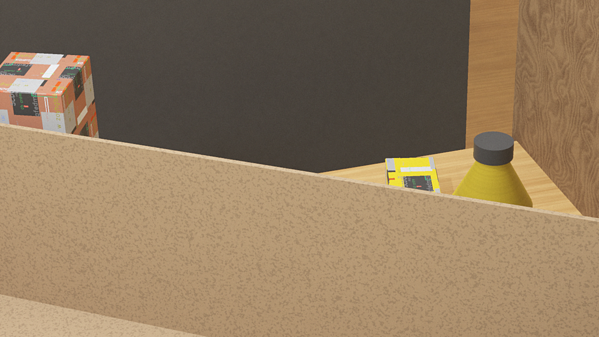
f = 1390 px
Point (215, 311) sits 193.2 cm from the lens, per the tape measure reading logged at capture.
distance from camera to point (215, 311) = 193.2 cm.
